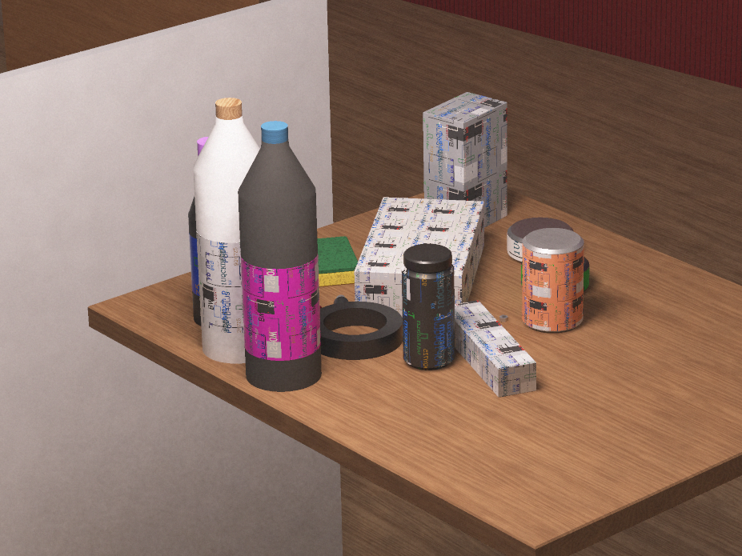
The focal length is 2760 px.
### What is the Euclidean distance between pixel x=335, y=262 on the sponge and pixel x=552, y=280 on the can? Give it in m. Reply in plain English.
Straight-line distance, pixel x=335, y=262 on the sponge to pixel x=552, y=280 on the can: 0.32 m.

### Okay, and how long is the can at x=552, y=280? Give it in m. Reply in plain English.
The true length of the can at x=552, y=280, not its pixel size, is 0.13 m.

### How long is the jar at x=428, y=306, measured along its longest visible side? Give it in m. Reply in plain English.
The overall length of the jar at x=428, y=306 works out to 0.15 m.

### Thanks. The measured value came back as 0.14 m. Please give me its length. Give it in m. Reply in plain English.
The span of the jar at x=428, y=306 along its longest direction is 0.14 m.

